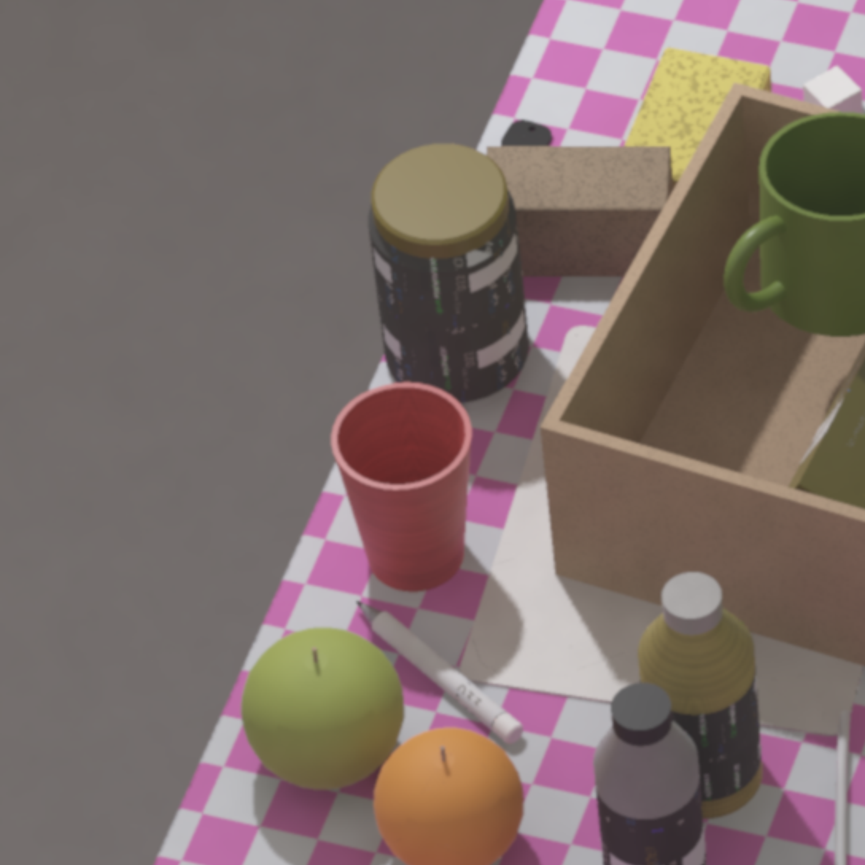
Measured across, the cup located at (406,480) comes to 0.06 meters.
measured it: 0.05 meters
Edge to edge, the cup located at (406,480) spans 0.05 meters.
